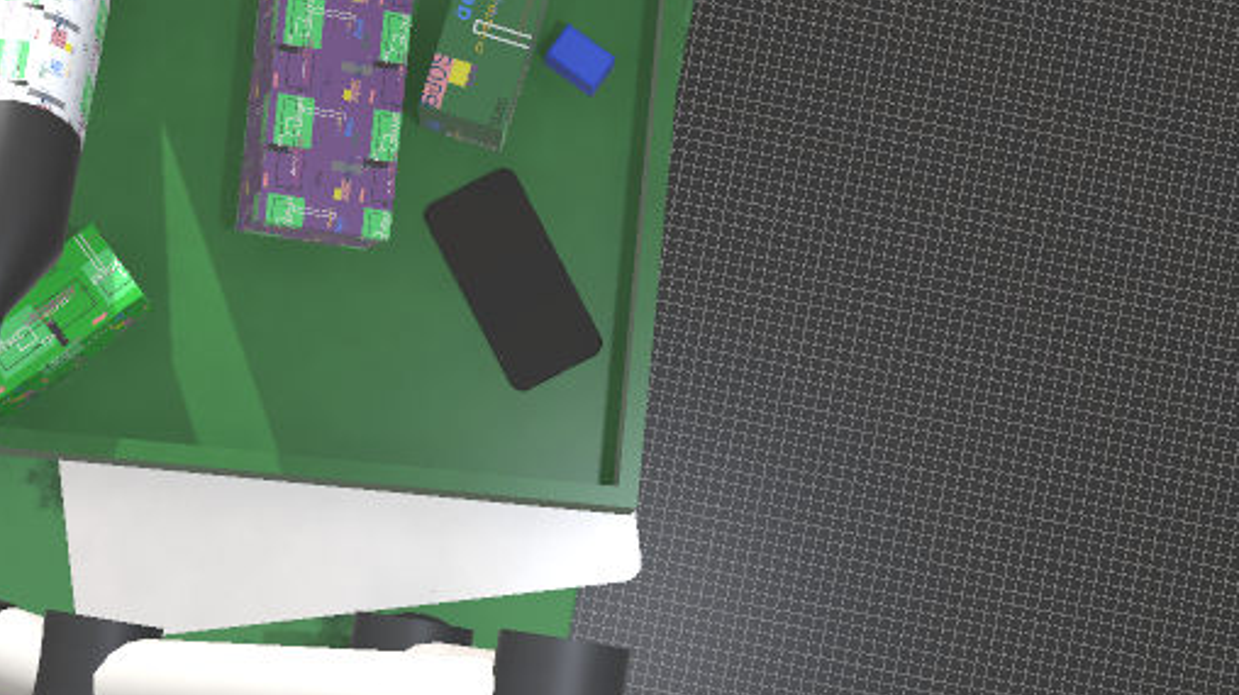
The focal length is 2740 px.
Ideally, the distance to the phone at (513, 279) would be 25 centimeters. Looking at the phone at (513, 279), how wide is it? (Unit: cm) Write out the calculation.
Distance from the camera ≈ 186.5 cm
Opposite edges: (470, 301), (556, 256)
Size in pixels = √((556 - 470)² + (301 - 256)²) = 97 px
True size = distance from the camera · size in pixels / focal length = 186.5 · 97 / 2740 = 6.6 cm
